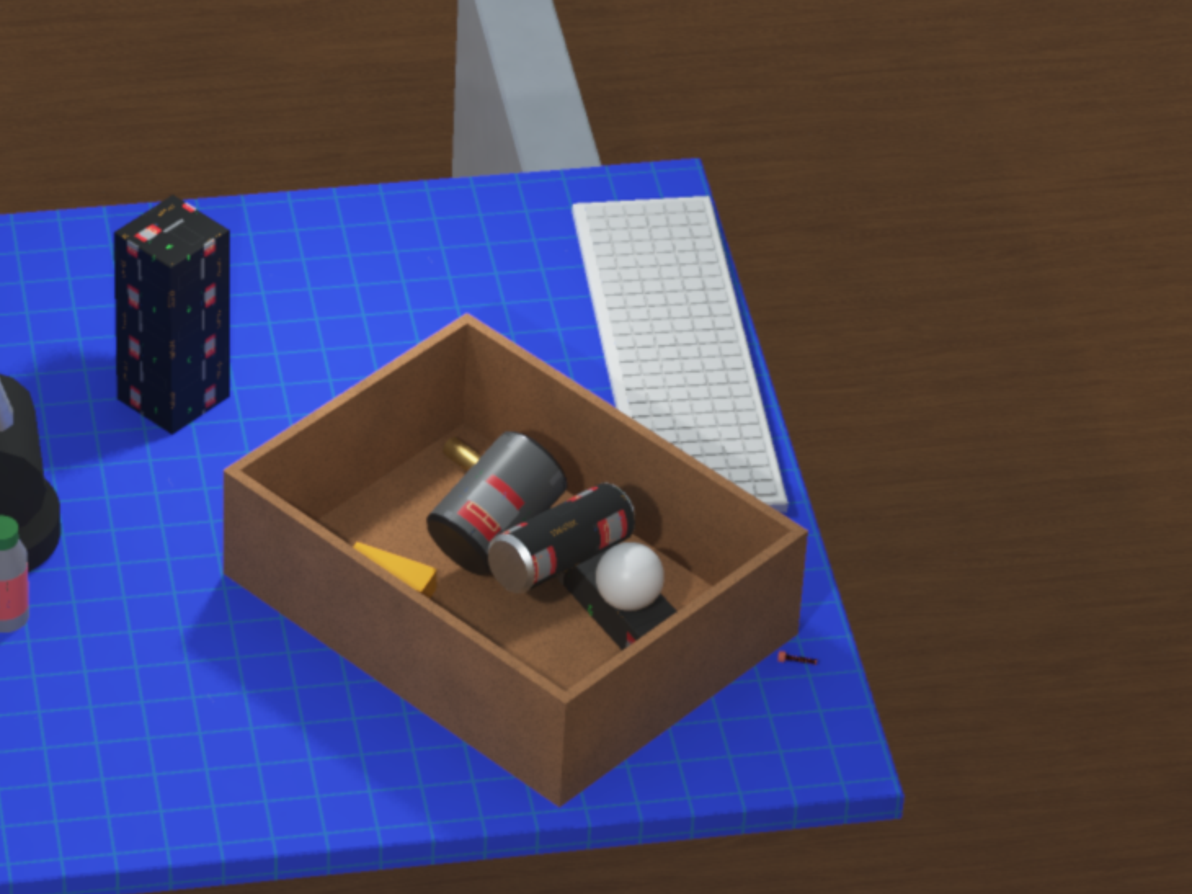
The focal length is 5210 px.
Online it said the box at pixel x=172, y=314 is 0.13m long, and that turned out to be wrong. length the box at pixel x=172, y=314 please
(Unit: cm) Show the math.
Distance from the camera ≈ 461.3 cm
Edge pixels: (171, 196), (171, 433)
Size in pixels = 433 − 196 = 237 px
Actual size = distance from the camera × size in pixels / focal length = 461.3 × 237 / 5210 = 21.0 cm
